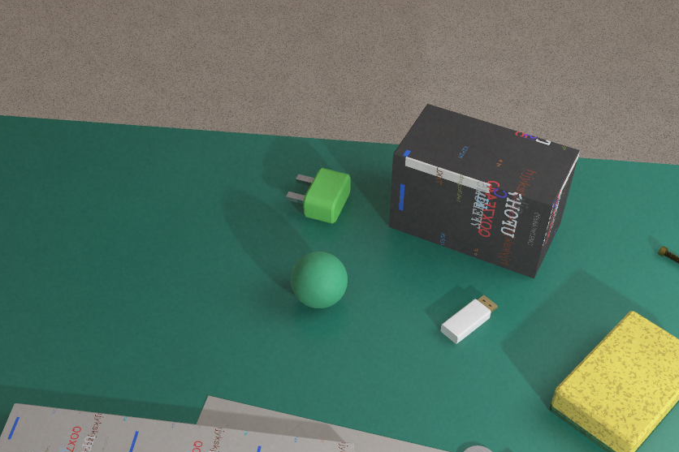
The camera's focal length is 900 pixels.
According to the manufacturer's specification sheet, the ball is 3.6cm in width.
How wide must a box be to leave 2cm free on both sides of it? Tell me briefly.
That comes to 7.6cm.

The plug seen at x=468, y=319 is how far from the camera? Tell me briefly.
Depth: 57.8cm.

